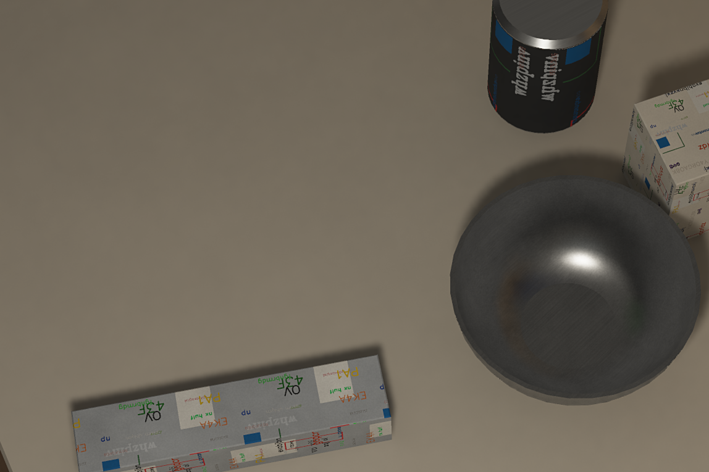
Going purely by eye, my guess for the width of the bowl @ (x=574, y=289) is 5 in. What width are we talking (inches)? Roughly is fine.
6

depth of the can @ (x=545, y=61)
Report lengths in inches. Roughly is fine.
47

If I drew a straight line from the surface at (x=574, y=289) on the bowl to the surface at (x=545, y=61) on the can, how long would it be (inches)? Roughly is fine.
6

